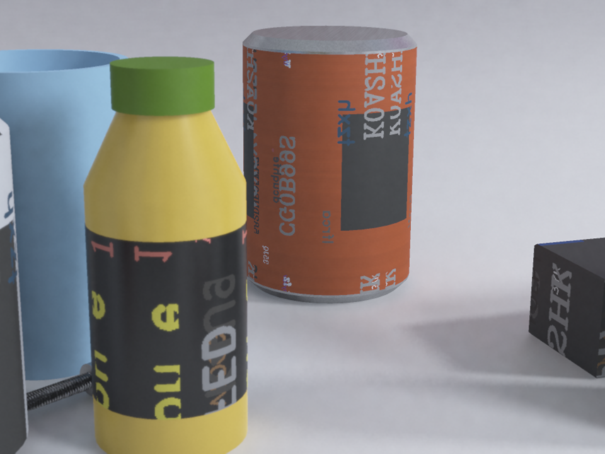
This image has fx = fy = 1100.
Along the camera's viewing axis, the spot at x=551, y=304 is 416 millimeters out.
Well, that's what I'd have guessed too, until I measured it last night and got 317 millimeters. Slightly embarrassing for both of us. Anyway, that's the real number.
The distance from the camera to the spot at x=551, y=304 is 317 millimeters.
